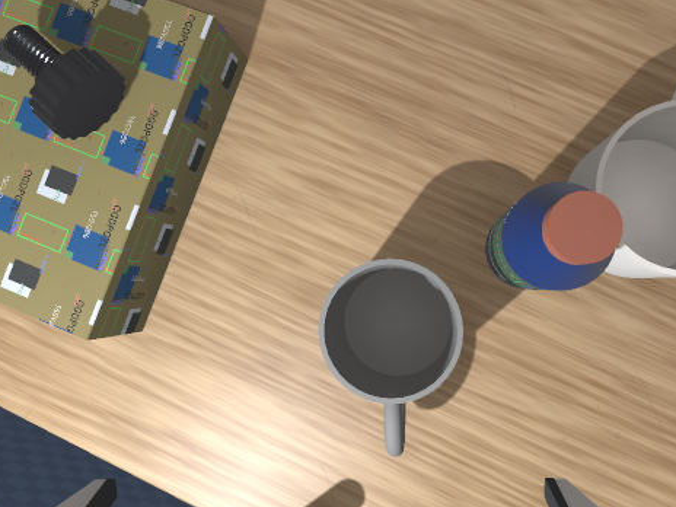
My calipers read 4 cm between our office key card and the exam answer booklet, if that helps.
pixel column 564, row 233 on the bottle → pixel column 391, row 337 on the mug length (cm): 18
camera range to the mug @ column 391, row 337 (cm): 41
